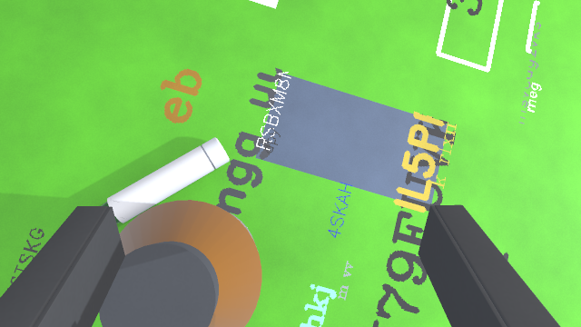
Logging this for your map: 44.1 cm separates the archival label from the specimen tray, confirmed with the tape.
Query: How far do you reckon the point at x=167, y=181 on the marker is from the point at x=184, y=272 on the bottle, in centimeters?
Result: Approximately 12.9 cm
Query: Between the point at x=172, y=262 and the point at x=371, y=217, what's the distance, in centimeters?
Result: Approximately 17.2 cm
